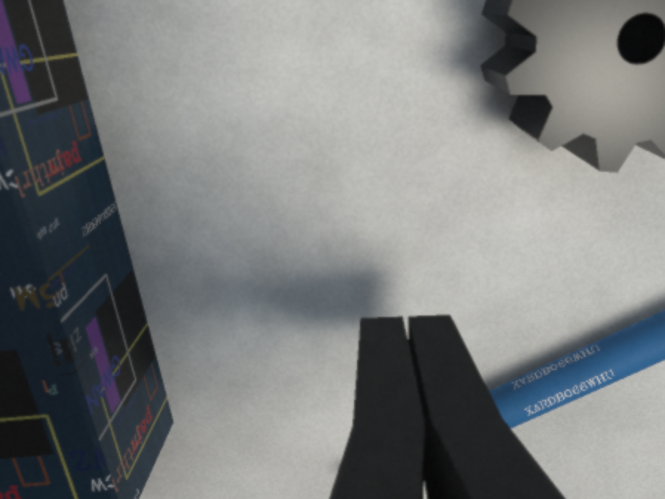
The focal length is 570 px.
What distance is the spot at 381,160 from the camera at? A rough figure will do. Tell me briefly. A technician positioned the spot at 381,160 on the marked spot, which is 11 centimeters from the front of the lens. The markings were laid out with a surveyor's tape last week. The camera is separated from the spot at 381,160 by 11 centimeters.
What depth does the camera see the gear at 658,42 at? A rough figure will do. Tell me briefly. The z-distance from the camera to the gear at 658,42 is 8 centimeters.
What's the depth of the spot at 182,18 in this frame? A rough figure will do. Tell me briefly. The camera sees the spot at 182,18 at a depth of 10 centimeters.
